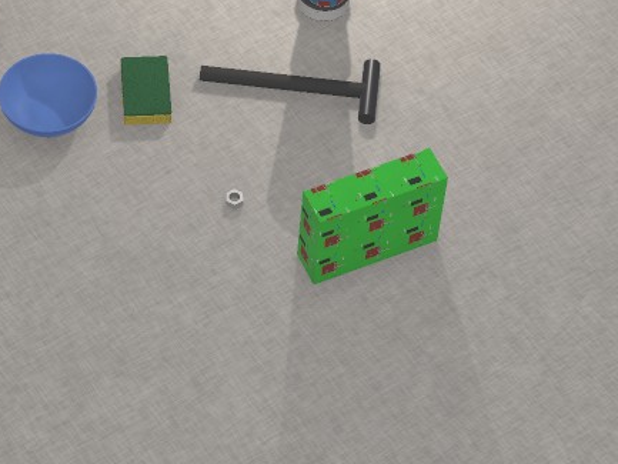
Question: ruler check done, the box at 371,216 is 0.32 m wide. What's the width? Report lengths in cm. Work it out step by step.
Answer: Physical span = 32.0 cm, as given
So the width is 32.0 cm.
